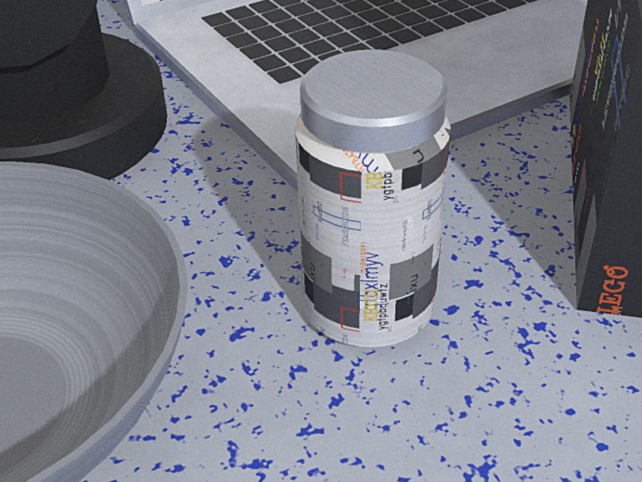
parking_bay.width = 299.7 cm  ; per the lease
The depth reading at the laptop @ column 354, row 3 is 63.4 cm.
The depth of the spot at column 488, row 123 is 52.4 cm.
